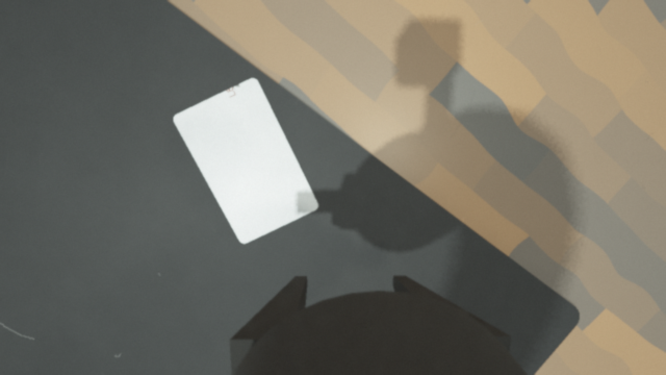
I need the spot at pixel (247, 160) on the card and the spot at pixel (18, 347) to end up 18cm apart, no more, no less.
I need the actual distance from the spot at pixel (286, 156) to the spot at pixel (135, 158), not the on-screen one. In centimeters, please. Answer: Around 8.9cm.
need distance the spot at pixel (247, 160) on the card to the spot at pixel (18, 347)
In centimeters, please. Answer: It comes to 18.9cm.
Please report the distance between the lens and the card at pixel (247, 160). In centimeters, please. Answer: 16.8cm.
